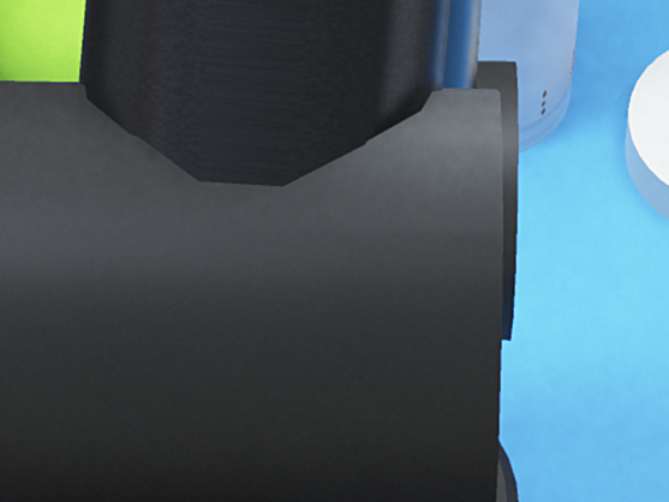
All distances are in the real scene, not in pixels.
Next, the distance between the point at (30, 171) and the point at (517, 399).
Taking depth into account, the point at (30, 171) and the point at (517, 399) are 66.6 cm apart.
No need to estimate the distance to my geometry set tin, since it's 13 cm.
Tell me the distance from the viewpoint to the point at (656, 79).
The distance from the camera to the point at (656, 79) is 131.9 cm.
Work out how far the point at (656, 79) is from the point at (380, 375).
The distance from the point at (656, 79) to the point at (380, 375) is 72.1 cm.
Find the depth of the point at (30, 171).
The depth of the point at (30, 171) is 61.6 cm.
